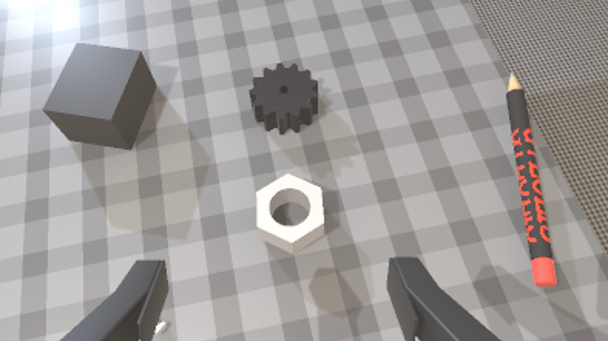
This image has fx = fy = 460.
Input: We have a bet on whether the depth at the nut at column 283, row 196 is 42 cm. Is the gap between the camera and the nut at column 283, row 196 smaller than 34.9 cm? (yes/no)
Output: Yes
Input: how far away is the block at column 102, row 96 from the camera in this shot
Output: About 28.7 cm from the camera.
